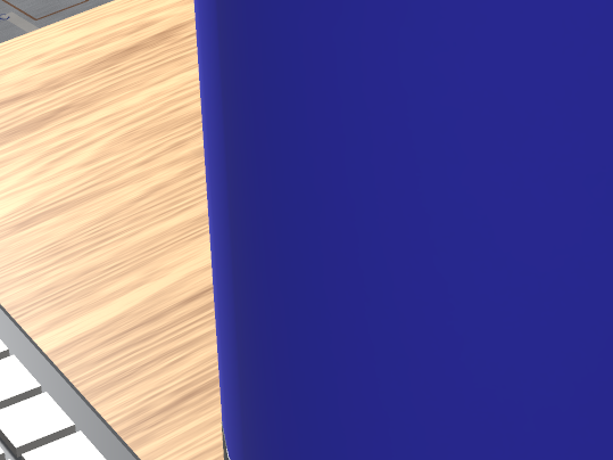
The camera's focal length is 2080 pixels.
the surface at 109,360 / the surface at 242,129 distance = 33 centimeters.
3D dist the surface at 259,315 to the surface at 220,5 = 4 centimeters.
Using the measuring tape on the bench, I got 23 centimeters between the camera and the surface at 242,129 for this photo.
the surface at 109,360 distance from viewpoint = 53 centimeters.
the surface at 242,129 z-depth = 23 centimeters.
